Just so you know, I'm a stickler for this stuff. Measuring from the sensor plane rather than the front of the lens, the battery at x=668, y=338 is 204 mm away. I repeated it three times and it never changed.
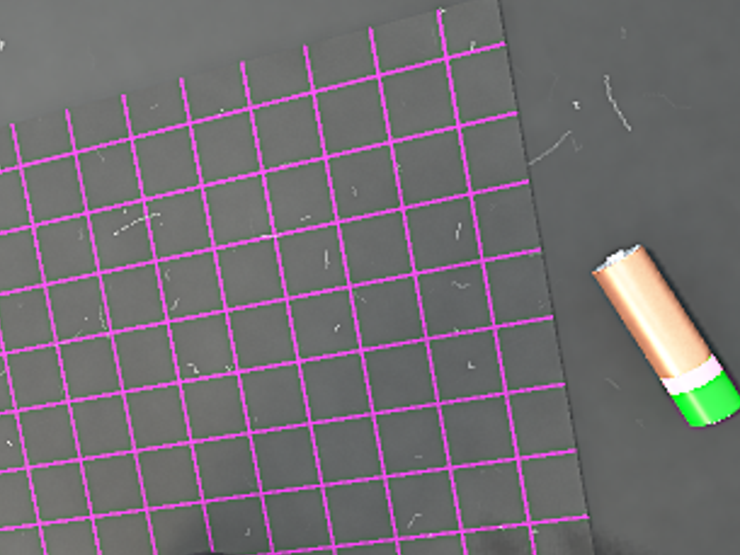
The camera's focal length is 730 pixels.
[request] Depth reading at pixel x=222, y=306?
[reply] 226 mm from the camera.
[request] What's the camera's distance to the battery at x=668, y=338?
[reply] According to the information above, 204 mm.
